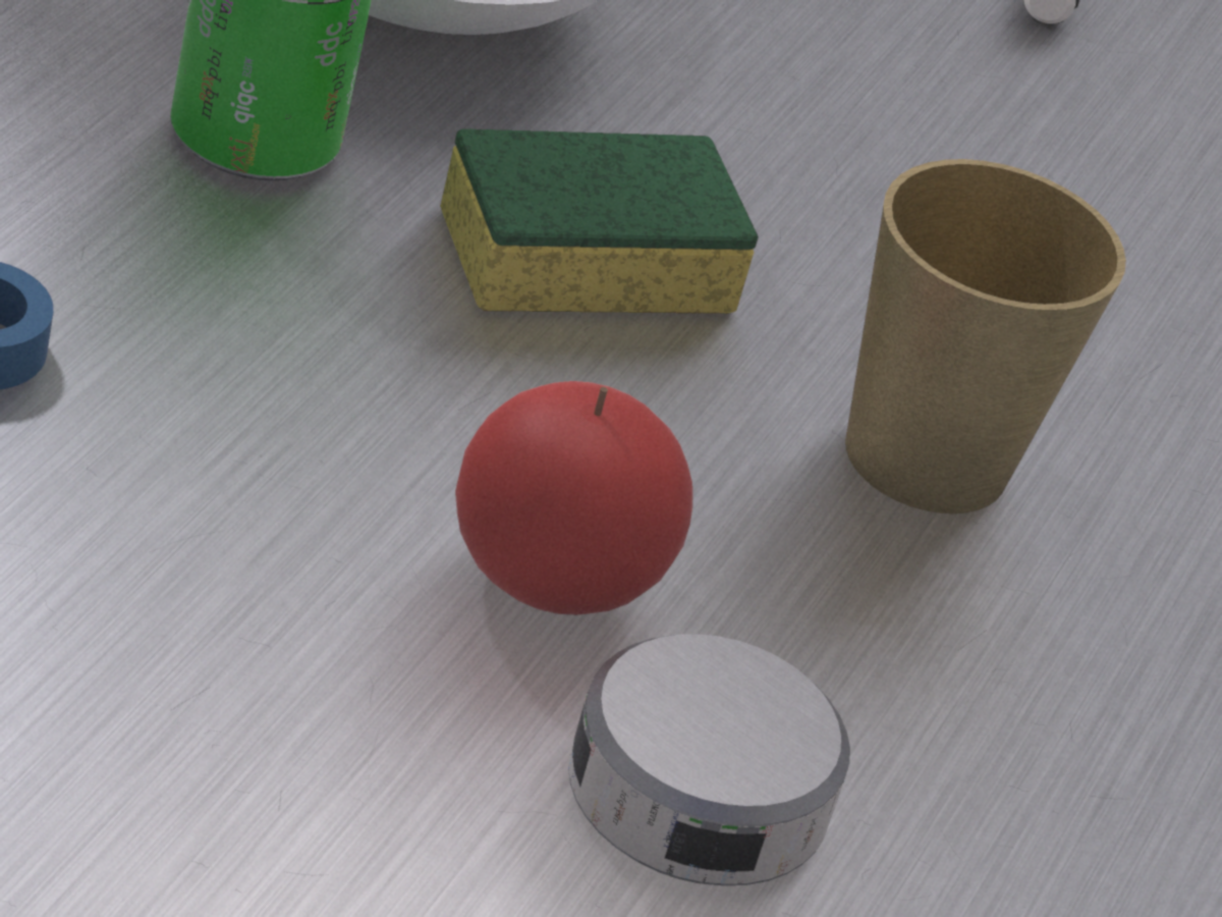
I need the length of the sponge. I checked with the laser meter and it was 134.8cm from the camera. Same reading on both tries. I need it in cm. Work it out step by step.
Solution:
Distance = 134.8 cm (from the question)
Endpoints: (445, 218), (754, 227)
Size in the image = √((754 − 445)² + (227 − 218)²) = 309 px
Focal length ≈ 3620 px
Physical size = distance × size in the image ÷ focal length = 134.8 × 309 ÷ 3620 = 11.5 cm
